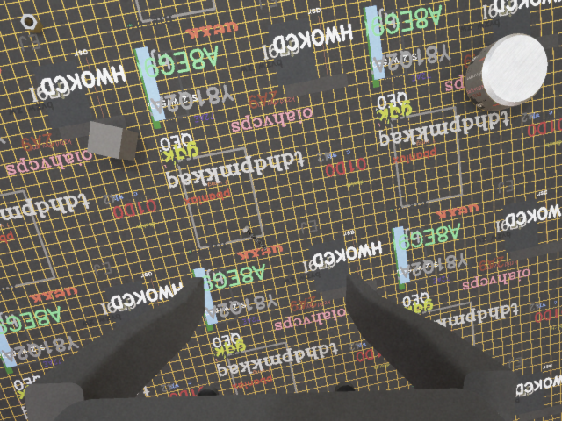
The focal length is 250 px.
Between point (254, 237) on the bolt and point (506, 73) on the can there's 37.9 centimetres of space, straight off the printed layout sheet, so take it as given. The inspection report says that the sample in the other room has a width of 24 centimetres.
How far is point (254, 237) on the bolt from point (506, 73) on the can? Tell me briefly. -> 37.9 centimetres
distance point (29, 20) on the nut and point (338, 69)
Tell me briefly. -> 37.9 centimetres
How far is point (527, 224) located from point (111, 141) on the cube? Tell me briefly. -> I get 58.5 centimetres.
